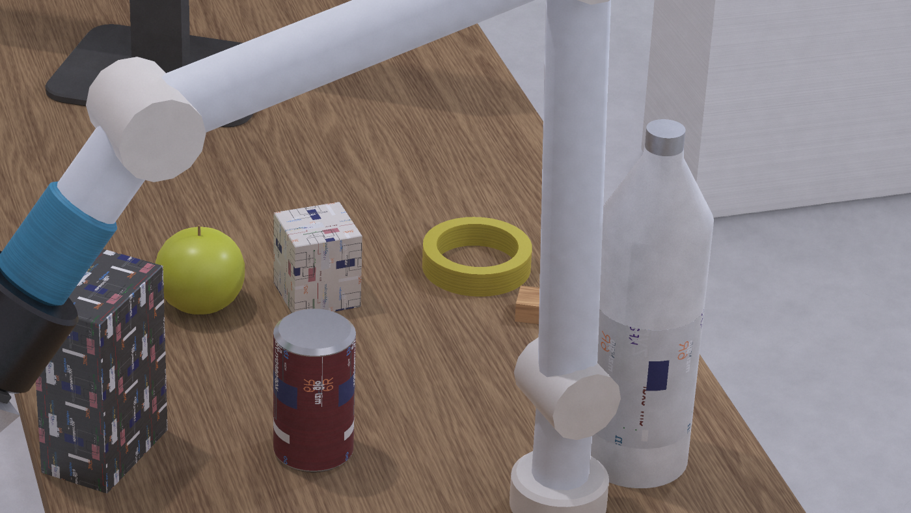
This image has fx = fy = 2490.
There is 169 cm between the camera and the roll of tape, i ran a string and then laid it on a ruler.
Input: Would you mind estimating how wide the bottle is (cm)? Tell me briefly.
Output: 6 cm wide.
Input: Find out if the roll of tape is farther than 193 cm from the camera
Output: No.
